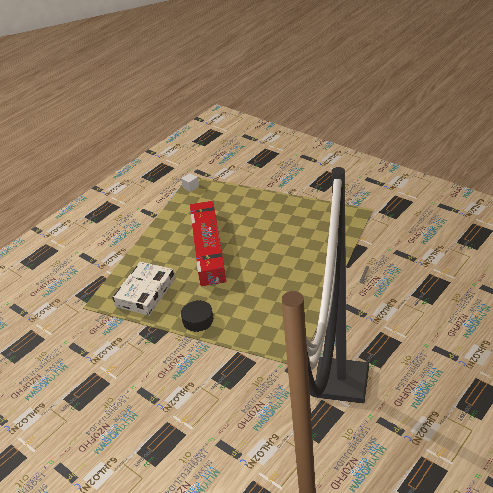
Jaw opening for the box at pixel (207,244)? about 4.5 cm
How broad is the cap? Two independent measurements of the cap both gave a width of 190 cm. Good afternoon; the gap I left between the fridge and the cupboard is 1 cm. About 5 cm, going by the photo. Is 190 cm a typo?
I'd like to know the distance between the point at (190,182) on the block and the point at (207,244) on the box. about 21.9 cm
